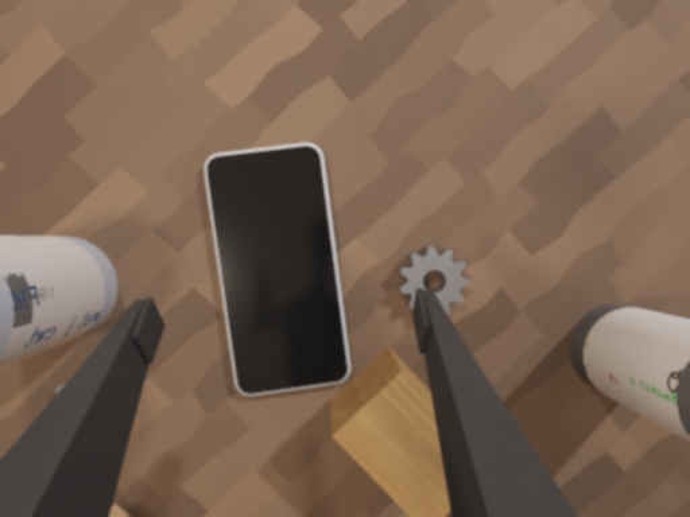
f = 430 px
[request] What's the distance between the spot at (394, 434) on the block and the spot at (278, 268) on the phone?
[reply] 0.113 m
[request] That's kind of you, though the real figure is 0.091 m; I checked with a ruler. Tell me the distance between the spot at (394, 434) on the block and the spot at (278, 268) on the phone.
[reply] 0.091 m
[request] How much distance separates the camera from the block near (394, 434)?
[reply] 0.179 m
